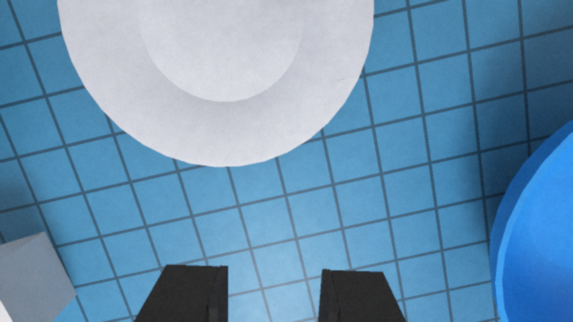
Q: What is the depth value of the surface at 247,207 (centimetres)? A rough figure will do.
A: 20 centimeters
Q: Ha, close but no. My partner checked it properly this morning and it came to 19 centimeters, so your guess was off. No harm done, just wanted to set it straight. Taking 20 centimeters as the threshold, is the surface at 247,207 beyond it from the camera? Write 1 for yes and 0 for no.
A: 0
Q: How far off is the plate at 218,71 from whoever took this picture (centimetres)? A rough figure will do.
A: 17 centimeters
